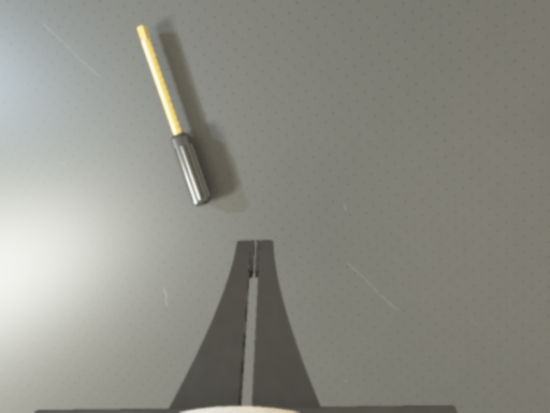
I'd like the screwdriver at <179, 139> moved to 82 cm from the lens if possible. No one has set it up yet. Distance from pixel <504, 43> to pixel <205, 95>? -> About 22 cm
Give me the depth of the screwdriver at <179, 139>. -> About 24 cm
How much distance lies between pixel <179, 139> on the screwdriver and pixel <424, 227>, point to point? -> About 20 cm
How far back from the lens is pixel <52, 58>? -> About 25 cm
